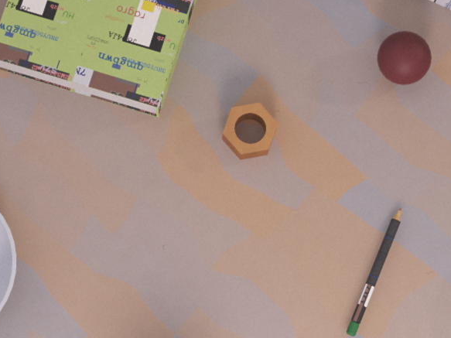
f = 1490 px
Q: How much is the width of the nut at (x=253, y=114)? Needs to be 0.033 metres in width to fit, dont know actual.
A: 0.039 metres
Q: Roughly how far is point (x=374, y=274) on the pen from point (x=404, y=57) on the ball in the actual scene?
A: 0.171 metres
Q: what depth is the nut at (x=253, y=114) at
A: 1.173 metres
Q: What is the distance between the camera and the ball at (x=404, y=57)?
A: 1.157 metres
